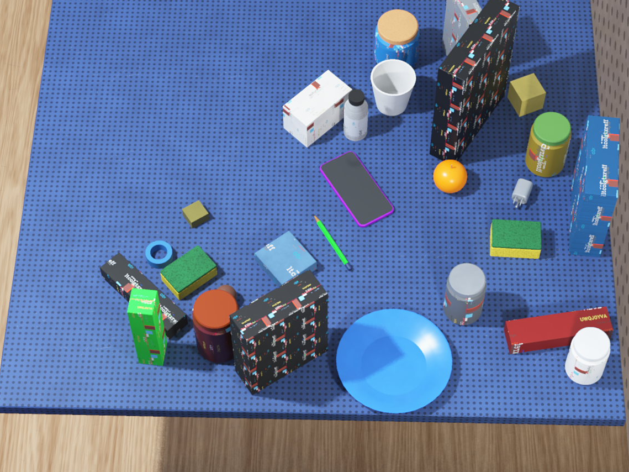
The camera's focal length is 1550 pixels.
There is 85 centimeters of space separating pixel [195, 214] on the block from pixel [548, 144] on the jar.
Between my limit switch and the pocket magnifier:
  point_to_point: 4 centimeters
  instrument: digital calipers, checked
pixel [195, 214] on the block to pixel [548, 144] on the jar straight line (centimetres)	85
